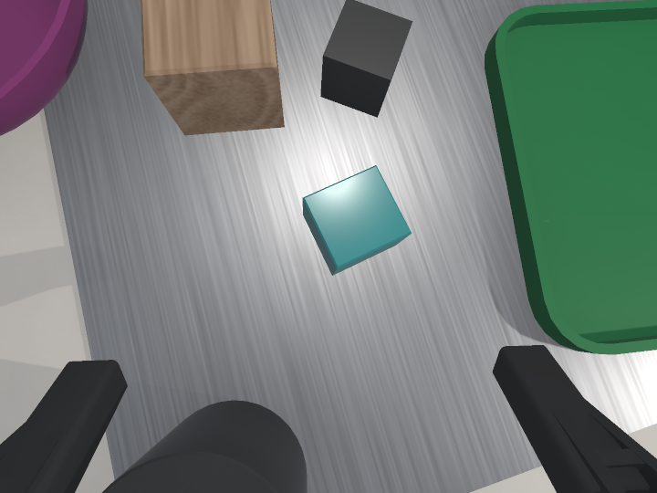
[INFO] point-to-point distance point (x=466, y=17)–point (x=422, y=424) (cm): 19
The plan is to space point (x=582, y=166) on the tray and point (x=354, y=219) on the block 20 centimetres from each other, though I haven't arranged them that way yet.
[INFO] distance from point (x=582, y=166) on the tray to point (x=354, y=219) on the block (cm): 11
